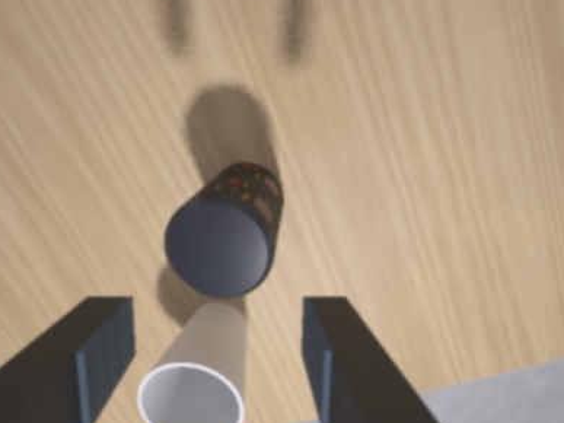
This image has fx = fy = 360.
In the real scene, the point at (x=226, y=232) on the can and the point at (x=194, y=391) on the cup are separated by 8 inches, point to point.
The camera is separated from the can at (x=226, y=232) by 8 inches.
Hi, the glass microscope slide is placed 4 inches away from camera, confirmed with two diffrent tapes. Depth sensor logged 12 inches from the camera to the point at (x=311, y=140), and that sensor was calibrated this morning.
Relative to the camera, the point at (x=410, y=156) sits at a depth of 12 inches.
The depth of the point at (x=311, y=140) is 12 inches.
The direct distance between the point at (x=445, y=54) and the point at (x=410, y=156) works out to 3 inches.
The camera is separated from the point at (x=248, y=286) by 8 inches.
